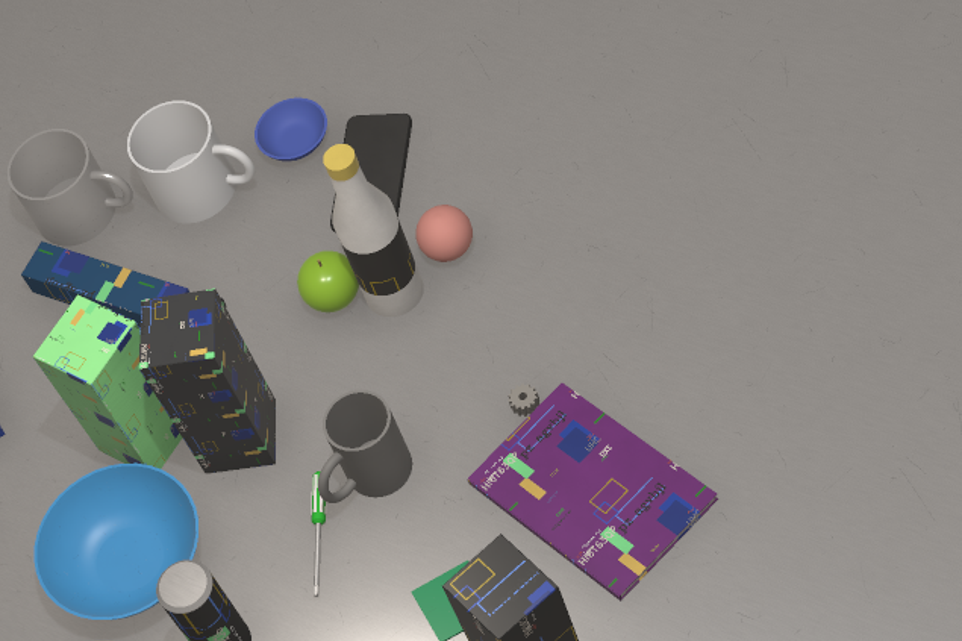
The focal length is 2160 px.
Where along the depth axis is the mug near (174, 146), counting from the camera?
2.32 metres
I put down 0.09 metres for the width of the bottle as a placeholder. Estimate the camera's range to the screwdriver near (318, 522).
2.07 metres
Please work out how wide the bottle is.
0.06 metres
